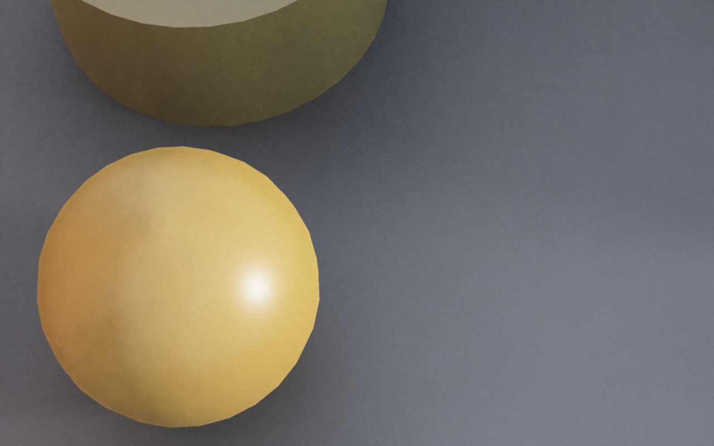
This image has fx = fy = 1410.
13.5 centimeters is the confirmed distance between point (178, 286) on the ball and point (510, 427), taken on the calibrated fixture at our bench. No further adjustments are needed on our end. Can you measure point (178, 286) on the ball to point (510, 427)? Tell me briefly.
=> The stated value is 13.5 centimeters.
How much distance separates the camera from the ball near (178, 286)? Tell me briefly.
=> Depth: 41.7 centimeters.
